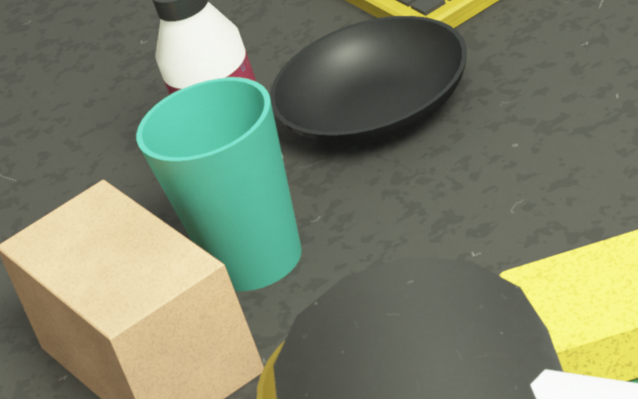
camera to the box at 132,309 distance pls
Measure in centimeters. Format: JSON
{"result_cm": 114.3}
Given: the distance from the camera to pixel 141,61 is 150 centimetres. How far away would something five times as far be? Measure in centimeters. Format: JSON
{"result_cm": 750}
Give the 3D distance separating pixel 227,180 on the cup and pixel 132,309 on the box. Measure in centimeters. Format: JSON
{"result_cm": 9.9}
